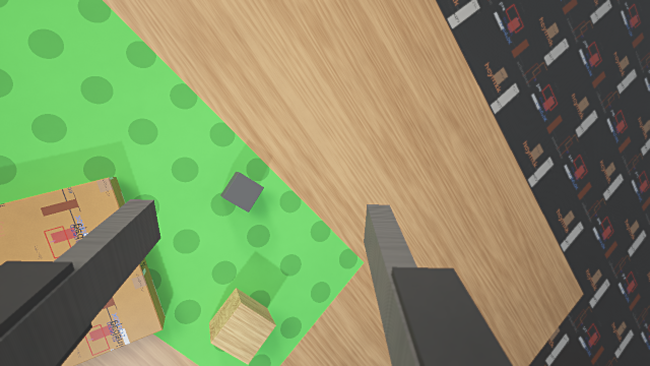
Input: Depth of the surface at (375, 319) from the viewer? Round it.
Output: about 43 centimetres
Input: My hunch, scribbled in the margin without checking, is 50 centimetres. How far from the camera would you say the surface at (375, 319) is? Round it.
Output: about 43 centimetres
